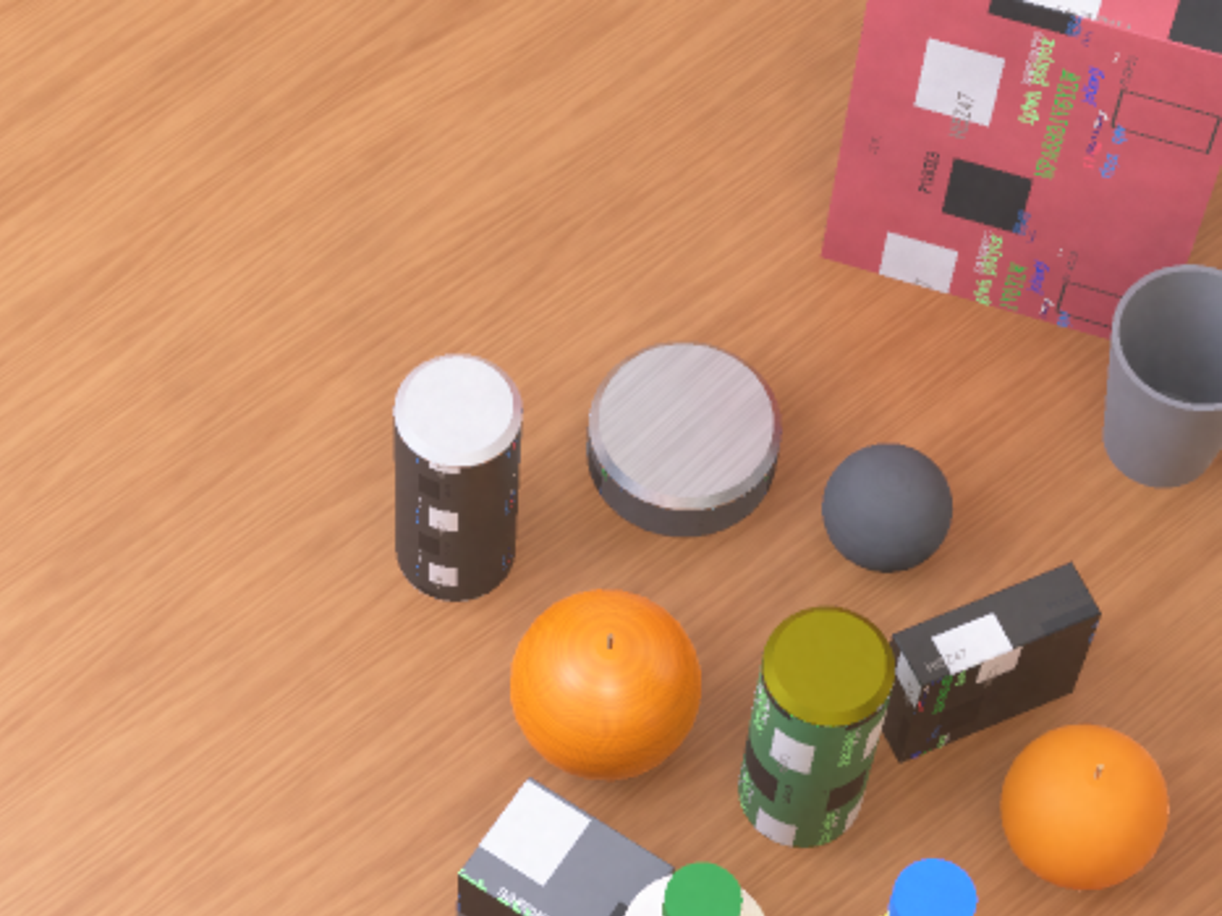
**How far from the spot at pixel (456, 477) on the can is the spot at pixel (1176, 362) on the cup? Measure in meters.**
Looks like 0.35 m.

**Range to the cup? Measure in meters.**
The cup sits about 1.7 m away.

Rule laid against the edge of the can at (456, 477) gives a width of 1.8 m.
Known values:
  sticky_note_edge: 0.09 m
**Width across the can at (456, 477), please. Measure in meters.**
Roughly 0.05 m. The 1.8 m figure must have the wrong number or unit.

